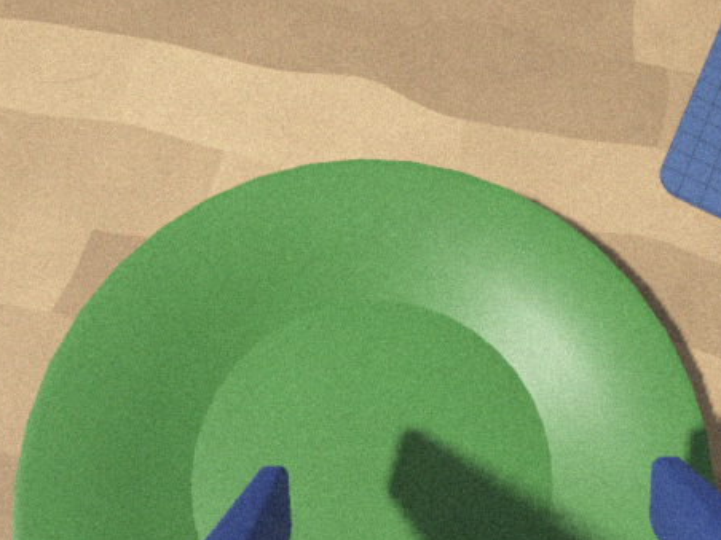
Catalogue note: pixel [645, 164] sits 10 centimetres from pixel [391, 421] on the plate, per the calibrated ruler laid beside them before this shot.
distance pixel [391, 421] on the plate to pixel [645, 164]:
10 centimetres
